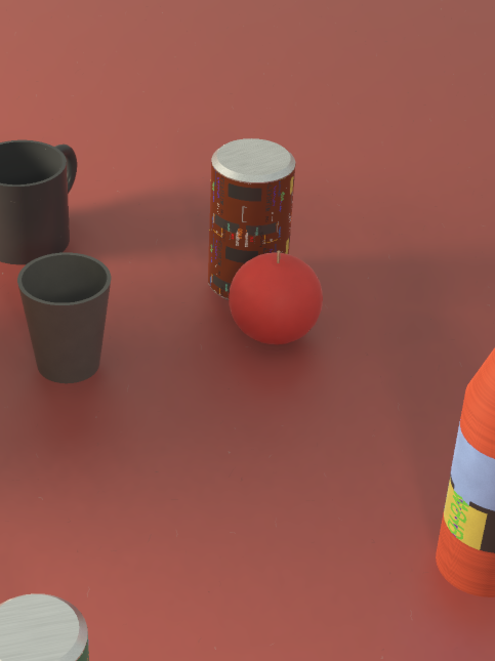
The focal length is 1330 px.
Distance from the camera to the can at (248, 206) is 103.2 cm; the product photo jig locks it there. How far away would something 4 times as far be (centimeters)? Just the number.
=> 412.8
